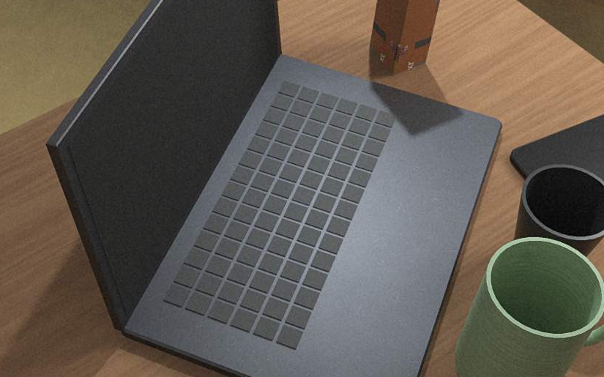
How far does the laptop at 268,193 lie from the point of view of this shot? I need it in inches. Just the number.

31

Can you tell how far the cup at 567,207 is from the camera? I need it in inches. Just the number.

30

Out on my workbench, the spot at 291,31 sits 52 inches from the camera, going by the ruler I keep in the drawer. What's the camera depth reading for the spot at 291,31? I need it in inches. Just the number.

52

